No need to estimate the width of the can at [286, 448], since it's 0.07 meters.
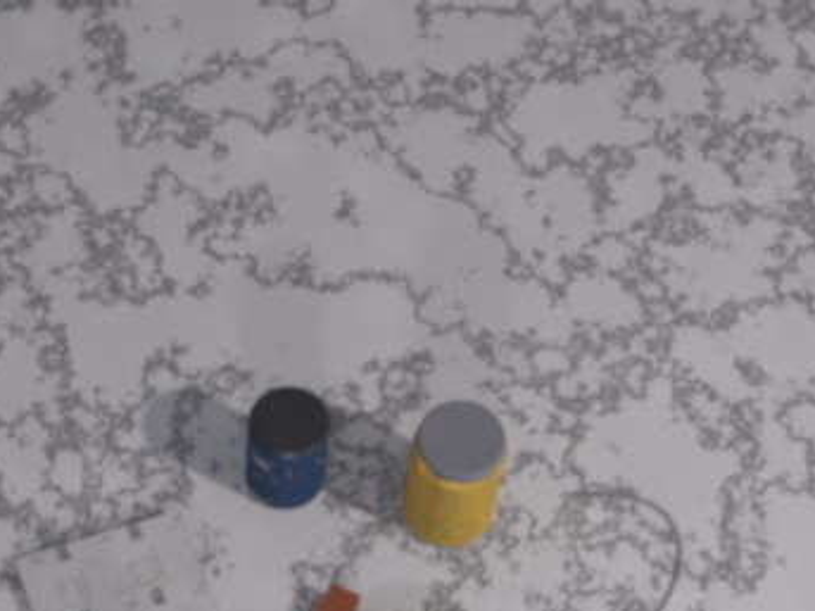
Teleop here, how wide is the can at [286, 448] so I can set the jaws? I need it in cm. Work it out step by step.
Real size ≈ 7.0 cm, as given
Answer: 7.0 cm
